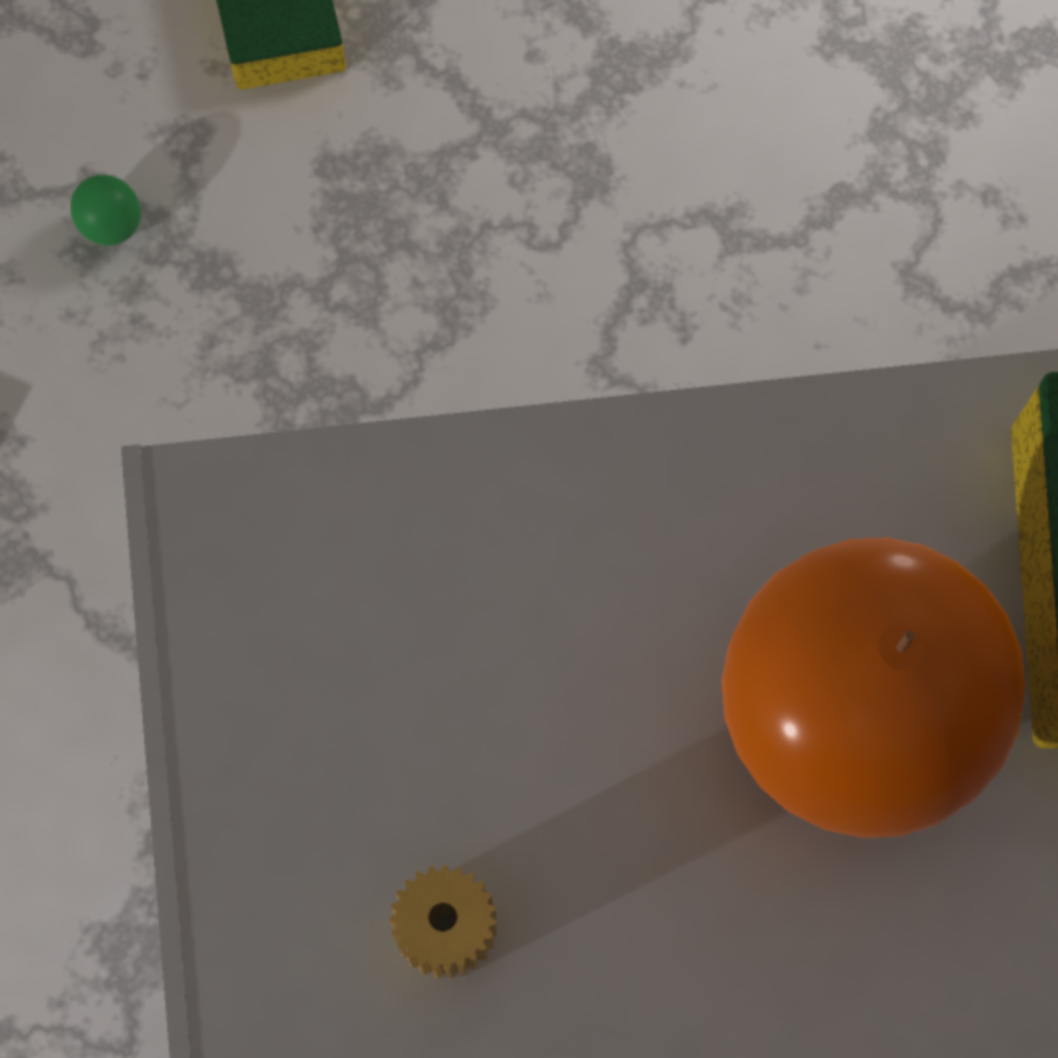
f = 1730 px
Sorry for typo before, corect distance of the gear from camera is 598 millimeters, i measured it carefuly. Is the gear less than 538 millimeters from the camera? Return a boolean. False
